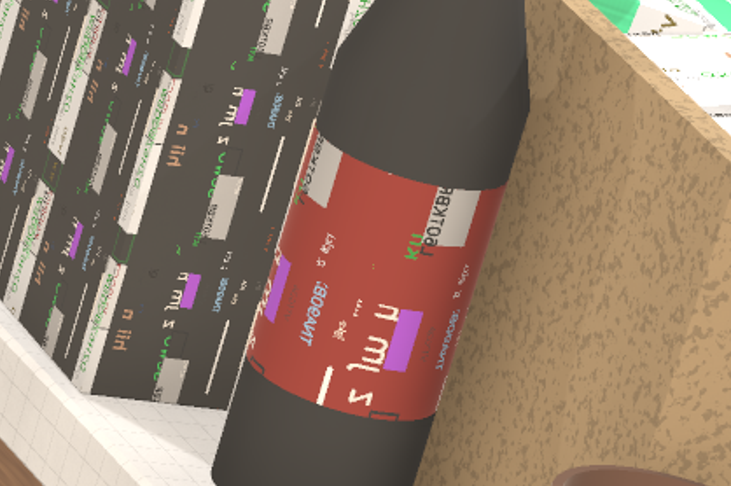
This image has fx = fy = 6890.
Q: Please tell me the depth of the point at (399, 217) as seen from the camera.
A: Its depth is about 2.03 metres.
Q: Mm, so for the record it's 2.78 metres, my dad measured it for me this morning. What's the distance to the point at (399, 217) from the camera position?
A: No need to estimate: it's 2.78 metres.
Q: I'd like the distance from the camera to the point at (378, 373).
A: It's 2.8 metres away.
